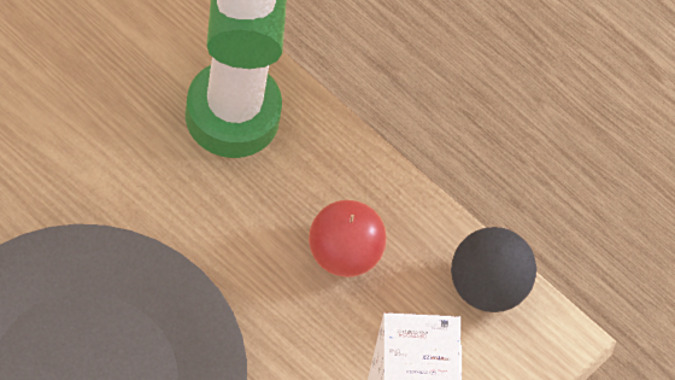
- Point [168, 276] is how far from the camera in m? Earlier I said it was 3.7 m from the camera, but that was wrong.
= 3.21
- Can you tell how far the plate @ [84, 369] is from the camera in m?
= 3.17
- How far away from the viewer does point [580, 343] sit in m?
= 3.23
